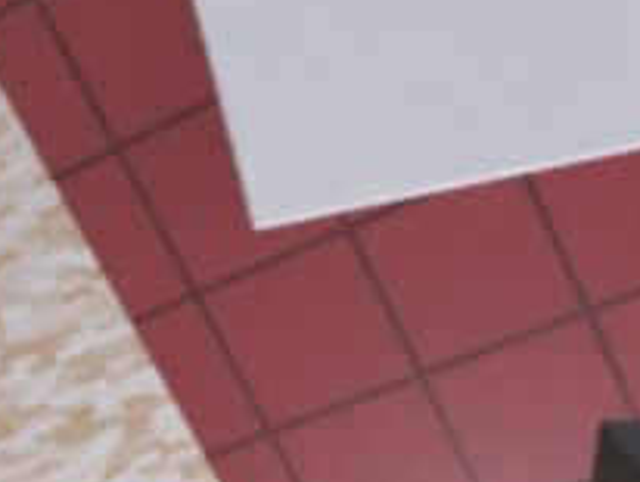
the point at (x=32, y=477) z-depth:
136.5 cm
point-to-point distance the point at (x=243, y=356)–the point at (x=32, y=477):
117.4 cm
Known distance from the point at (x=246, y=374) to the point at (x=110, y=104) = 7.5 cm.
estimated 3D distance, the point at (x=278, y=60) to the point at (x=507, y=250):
9.4 cm
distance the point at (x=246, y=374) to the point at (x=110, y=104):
7.5 cm
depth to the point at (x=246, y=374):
27.7 cm
